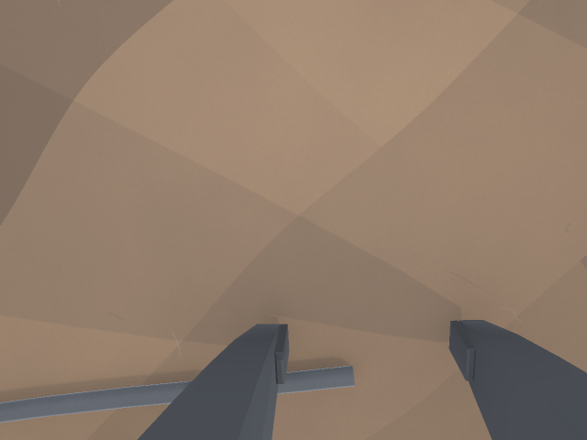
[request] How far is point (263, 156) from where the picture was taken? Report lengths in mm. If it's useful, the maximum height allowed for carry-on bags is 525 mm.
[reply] I'd say 103 mm.
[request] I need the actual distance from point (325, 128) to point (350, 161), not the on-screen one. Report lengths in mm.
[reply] Just about 10 mm.
